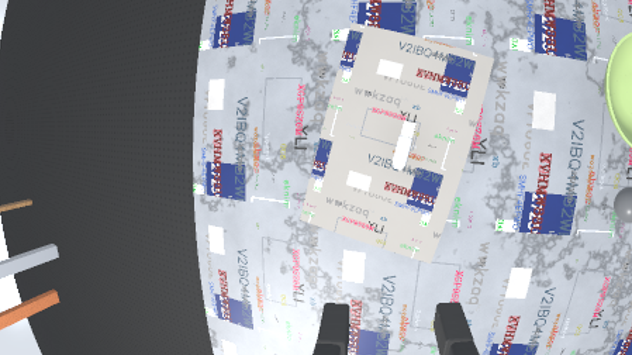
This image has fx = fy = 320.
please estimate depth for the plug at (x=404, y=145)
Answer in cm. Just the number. 29.9
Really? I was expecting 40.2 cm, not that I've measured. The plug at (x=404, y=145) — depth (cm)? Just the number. 29.9
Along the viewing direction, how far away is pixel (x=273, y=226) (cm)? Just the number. 38.9
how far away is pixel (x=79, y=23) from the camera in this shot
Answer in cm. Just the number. 153.7
